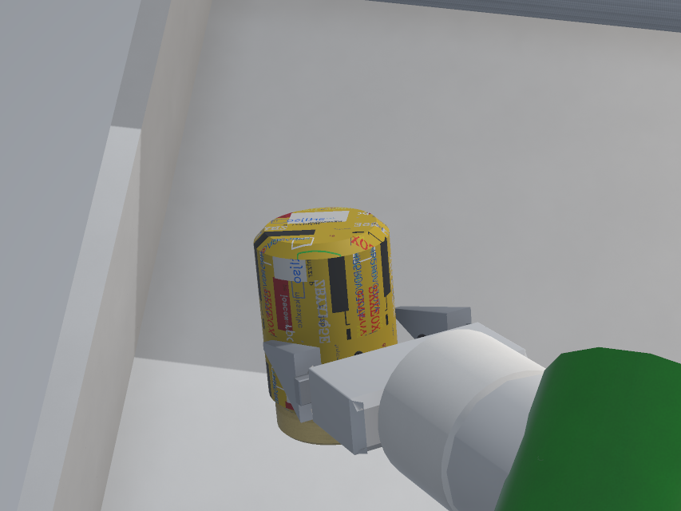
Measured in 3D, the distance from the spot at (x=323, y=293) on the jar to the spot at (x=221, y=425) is 30cm.
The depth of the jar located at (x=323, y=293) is 79cm.
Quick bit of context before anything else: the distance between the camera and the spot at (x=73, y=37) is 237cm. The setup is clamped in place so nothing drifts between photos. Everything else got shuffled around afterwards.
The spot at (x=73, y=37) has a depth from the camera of 237cm.
